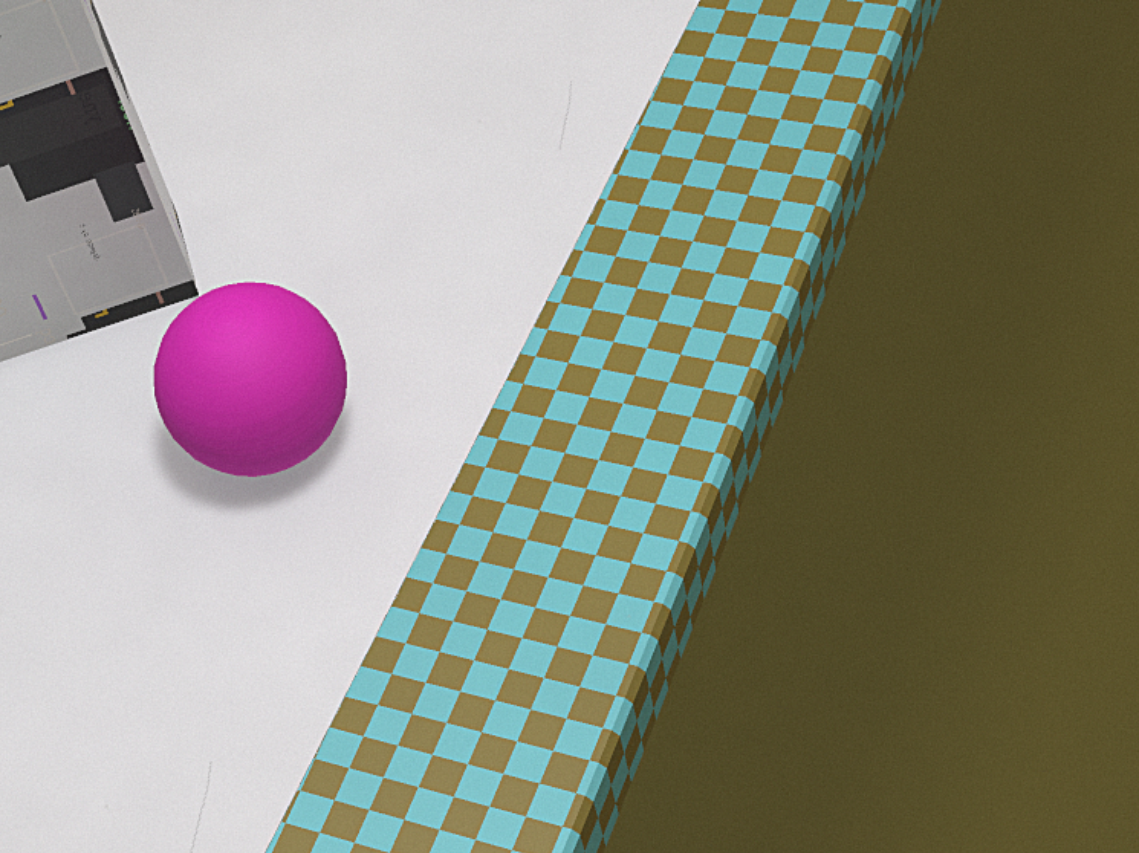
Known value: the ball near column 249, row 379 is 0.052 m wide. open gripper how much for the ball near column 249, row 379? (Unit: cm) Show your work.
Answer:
Actual size ≈ 5.2 cm, as given
No estimate is needed, so the answer is 5.2 cm.
